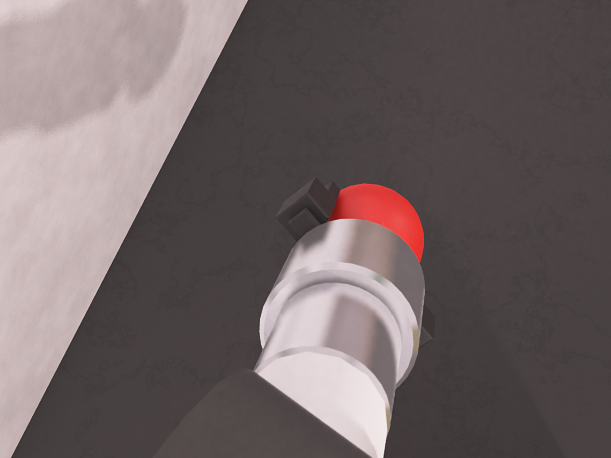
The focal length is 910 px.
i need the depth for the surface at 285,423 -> It's about 278 millimeters away.
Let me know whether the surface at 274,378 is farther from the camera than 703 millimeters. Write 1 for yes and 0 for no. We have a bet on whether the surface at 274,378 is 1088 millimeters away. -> 0.
